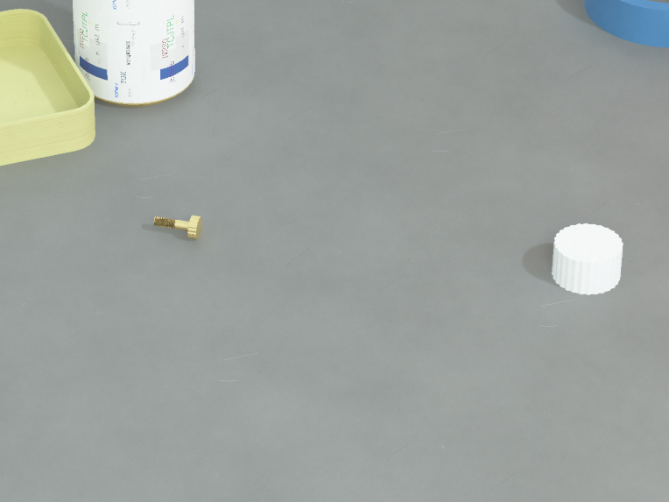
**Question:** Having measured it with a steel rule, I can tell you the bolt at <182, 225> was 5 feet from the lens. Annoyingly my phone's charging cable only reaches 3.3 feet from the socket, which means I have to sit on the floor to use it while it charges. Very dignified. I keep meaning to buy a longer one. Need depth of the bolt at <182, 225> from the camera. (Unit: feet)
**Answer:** 5

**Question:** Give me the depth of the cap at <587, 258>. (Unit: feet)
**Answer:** 5

